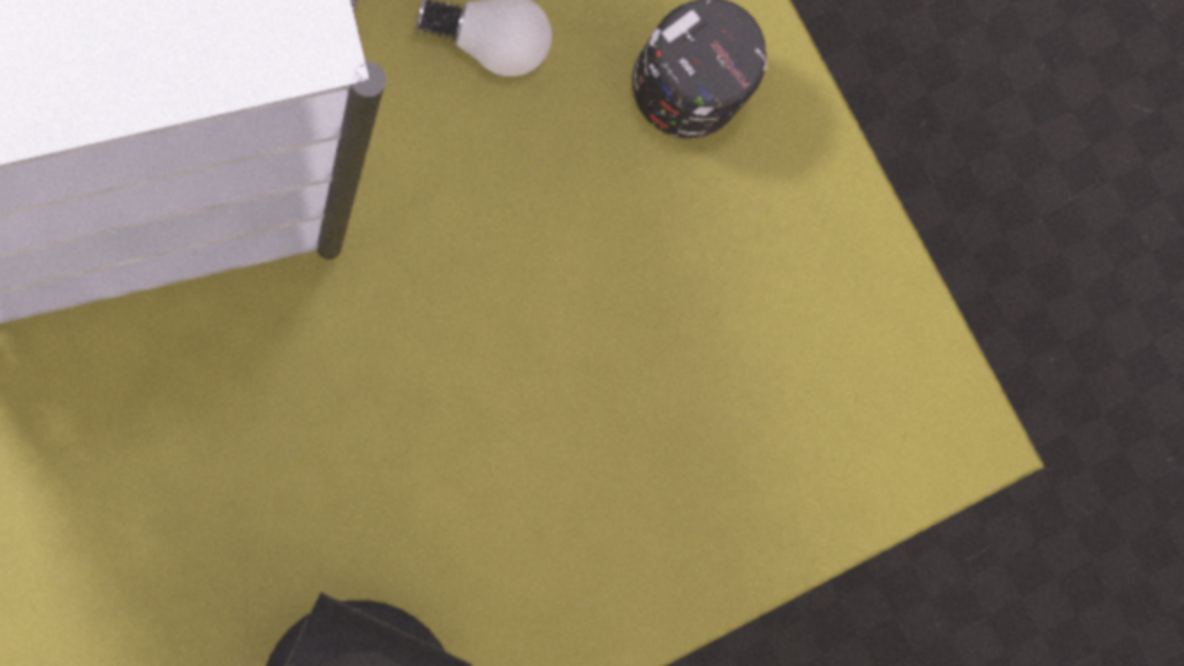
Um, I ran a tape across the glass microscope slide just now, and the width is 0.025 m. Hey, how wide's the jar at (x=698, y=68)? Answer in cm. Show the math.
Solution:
Depth ≈ 205.8 cm
Endpoints: (655, 29), (742, 105)
Apparent size = √((742 − 655)² + (105 − 29)²) = 116 px
Focal length ≈ 3650 px
Physical size = depth × apparent size / focal length = 205.8 × 116 / 3650 = 6.5 cm
